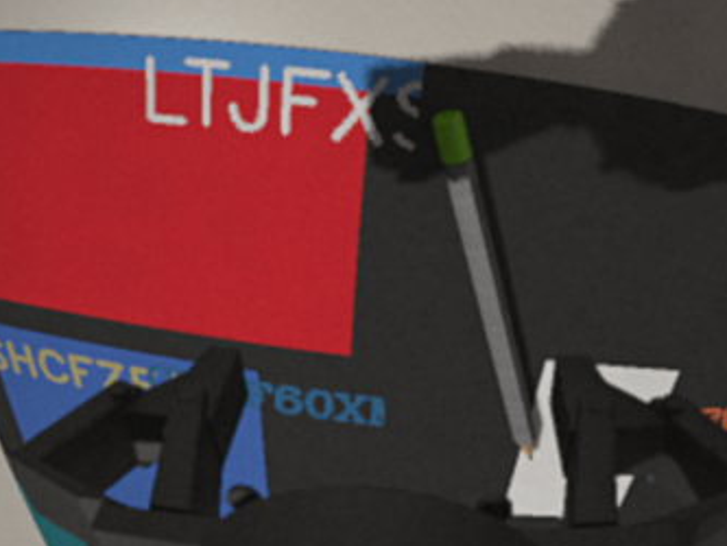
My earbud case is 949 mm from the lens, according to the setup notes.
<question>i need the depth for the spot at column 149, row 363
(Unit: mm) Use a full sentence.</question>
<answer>The z-distance from the camera to the spot at column 149, row 363 is 235 mm.</answer>
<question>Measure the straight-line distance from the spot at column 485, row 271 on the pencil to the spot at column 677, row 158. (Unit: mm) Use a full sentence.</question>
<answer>Measured point to point, the spot at column 485, row 271 on the pencil and the spot at column 677, row 158 are 64 mm apart.</answer>
